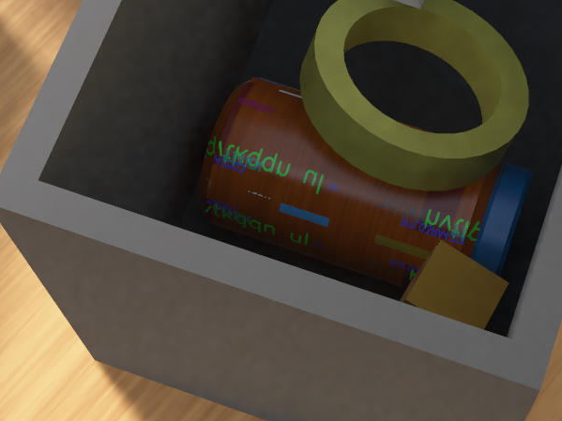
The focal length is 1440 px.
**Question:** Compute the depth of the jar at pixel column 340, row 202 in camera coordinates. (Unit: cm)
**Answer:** Around 65 centimeters.

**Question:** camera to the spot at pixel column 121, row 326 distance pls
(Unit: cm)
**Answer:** Around 61 centimeters.

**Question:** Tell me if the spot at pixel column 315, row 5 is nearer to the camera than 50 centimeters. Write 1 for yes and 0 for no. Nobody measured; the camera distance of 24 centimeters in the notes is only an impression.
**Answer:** 0.

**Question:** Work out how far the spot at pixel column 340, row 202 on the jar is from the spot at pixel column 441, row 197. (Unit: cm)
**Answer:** Around 5 centimeters.

